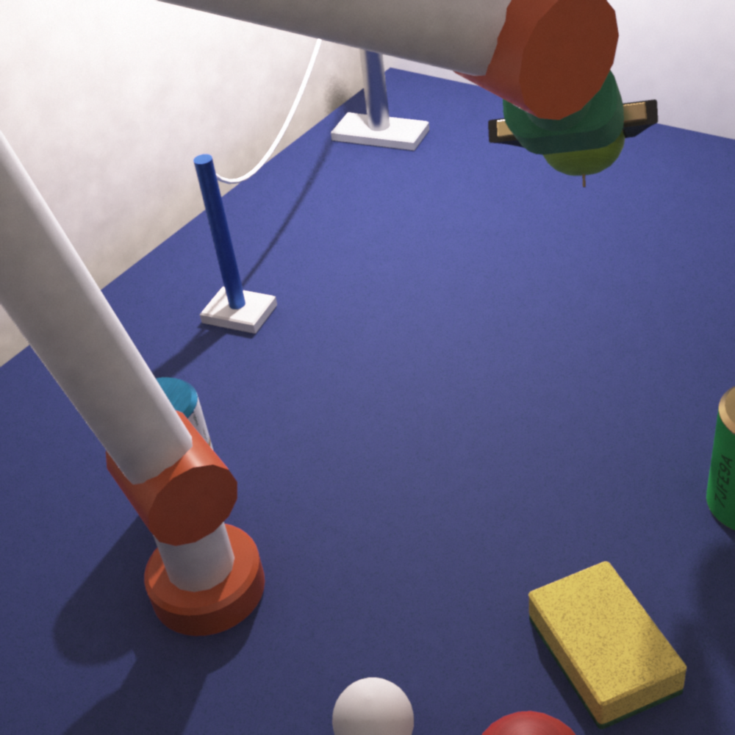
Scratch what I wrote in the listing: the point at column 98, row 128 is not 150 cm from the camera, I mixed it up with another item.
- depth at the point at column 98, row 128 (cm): 121.8
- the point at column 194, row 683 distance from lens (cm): 82.9
